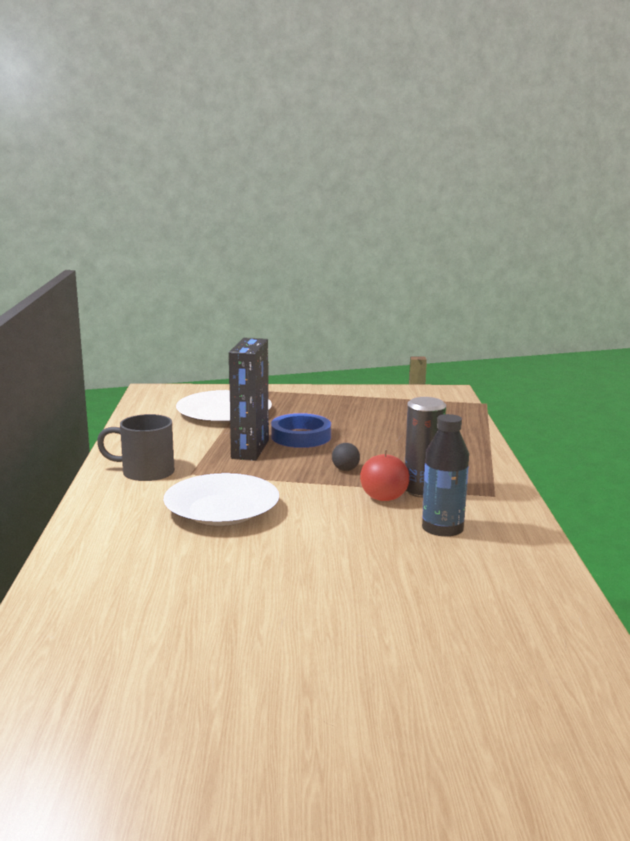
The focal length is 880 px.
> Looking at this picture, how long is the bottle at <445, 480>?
around 15.6 centimeters
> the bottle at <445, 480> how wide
Somewhere near 5.2 centimeters.
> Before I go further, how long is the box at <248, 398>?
Roughly 18.9 centimeters at its longest.
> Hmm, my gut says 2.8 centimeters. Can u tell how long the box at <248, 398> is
Estimated 18.9 centimeters.
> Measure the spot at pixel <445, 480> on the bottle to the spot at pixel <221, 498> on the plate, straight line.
About 31.7 centimeters, straight-line.
